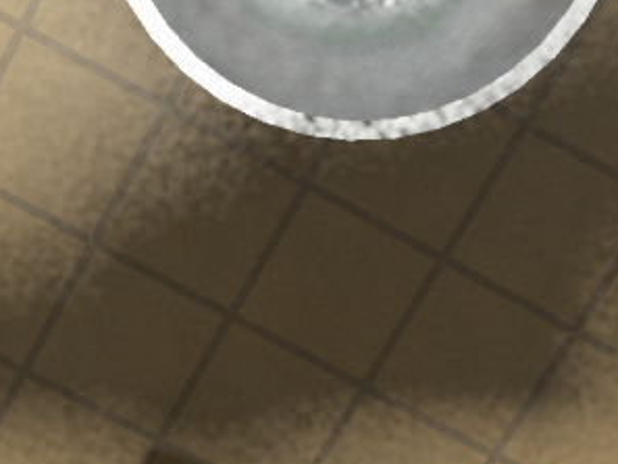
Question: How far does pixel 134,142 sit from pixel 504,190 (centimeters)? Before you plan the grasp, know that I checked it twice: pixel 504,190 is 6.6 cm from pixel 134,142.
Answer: 6.6 cm

